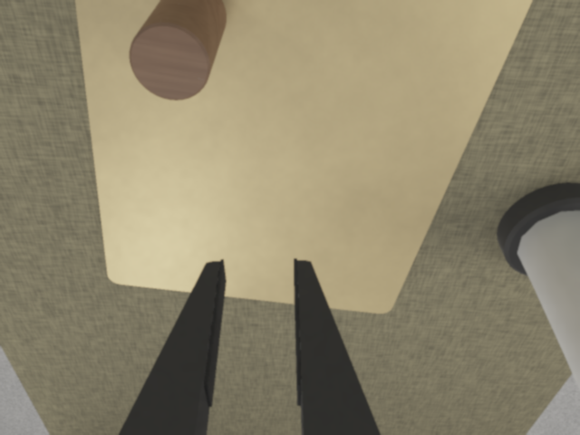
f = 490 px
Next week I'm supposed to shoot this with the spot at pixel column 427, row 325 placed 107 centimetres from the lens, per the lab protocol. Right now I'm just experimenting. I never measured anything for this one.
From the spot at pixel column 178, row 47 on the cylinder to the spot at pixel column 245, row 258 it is 24 centimetres.
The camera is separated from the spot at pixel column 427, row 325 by 51 centimetres.
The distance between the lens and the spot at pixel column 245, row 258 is 45 centimetres.
